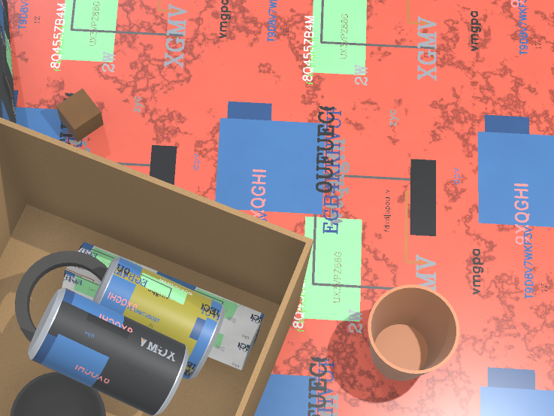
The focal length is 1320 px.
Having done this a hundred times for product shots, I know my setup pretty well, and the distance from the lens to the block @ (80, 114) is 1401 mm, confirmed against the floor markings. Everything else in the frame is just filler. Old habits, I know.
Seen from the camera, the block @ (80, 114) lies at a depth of 1401 mm.
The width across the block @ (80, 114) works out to 39 mm.
